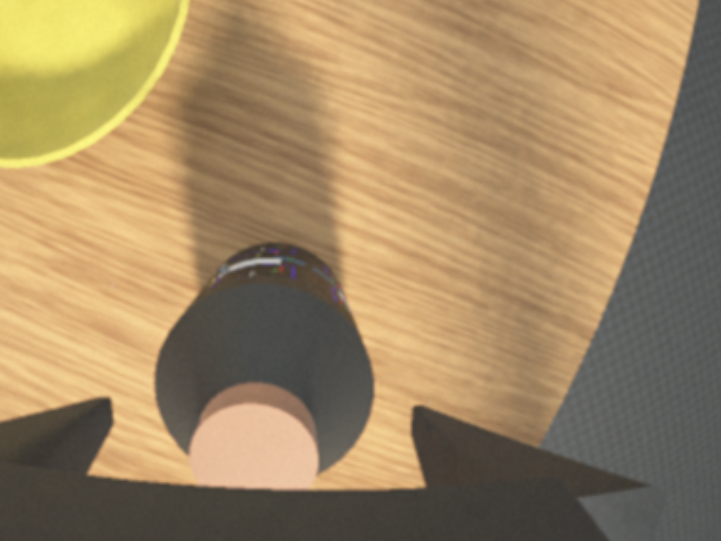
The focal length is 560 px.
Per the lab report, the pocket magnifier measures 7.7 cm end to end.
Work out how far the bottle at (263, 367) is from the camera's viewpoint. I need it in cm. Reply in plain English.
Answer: That's 13.9 centimetres.
